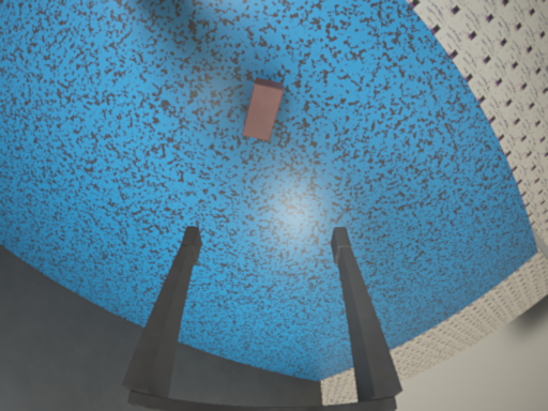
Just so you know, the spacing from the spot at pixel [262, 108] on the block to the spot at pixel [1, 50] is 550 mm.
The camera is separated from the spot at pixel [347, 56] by 376 mm.
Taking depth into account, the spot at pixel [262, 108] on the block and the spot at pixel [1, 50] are 550 mm apart.
